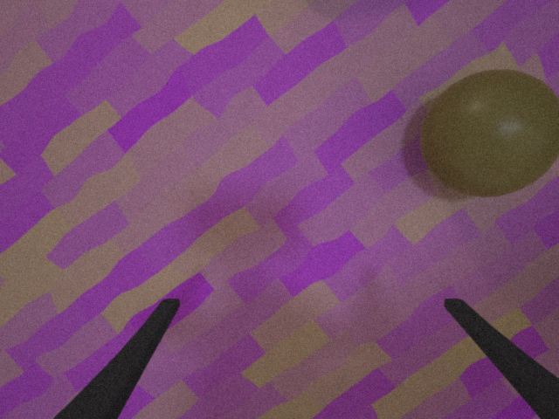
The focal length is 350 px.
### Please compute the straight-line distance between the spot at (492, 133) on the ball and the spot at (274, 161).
4.7 inches.

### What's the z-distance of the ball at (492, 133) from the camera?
6.2 inches.

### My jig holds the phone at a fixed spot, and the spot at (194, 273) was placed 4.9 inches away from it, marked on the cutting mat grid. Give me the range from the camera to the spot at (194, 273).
4.9 inches.

